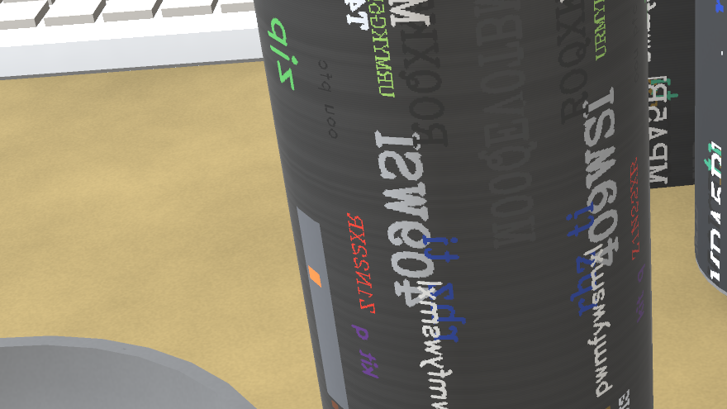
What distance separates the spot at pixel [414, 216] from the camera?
0.179 m
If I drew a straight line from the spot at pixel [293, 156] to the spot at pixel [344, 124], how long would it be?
0.015 m
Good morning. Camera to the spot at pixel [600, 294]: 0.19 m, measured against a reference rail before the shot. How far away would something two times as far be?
0.38 m
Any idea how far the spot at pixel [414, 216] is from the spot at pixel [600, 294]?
0.03 m
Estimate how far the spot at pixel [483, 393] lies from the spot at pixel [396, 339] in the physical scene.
0.014 m
